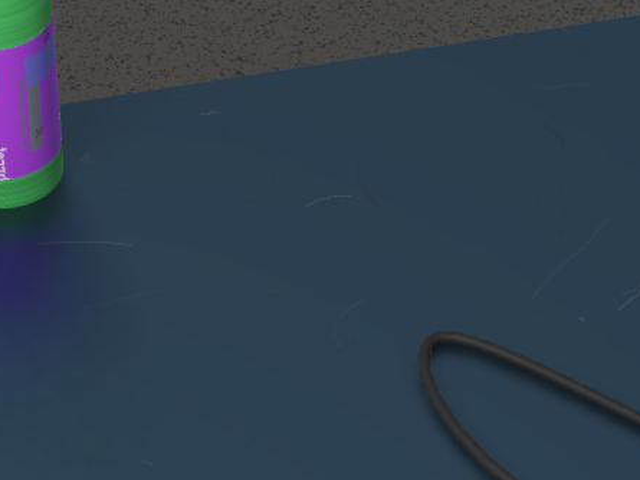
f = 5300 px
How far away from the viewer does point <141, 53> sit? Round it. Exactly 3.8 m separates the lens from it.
3.8 m.
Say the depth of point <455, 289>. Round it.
2.1 m.
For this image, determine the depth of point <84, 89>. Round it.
3.8 m.
